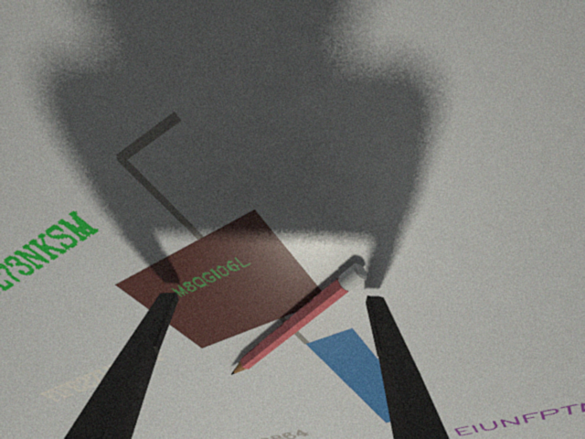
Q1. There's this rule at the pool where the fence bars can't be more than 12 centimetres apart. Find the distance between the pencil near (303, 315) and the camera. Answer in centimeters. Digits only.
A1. 15.4

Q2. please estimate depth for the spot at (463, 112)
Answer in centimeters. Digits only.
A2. 10.2

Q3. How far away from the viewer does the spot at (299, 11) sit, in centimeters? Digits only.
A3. 8.7

